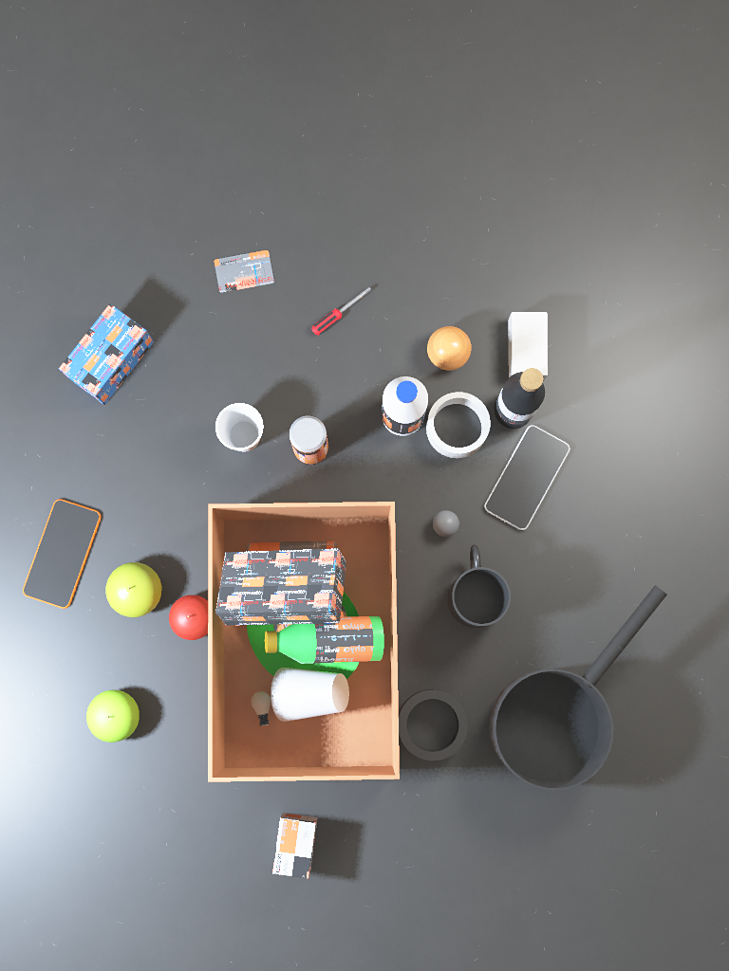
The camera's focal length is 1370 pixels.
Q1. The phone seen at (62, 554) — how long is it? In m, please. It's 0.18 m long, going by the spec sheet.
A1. 0.18 m

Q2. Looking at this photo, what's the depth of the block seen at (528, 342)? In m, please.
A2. 2.4 m

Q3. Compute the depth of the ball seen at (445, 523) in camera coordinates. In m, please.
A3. 2.37 m

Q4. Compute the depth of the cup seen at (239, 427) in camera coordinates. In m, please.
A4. 2.43 m

